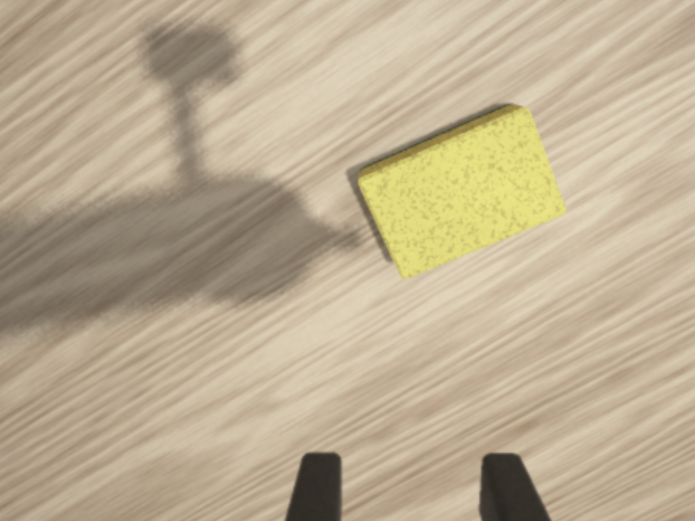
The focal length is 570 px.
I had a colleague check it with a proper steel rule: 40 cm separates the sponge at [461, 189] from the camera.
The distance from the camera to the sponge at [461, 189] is 40 cm.
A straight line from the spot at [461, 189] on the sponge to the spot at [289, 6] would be 18 cm long.
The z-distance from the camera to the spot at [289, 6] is 41 cm.
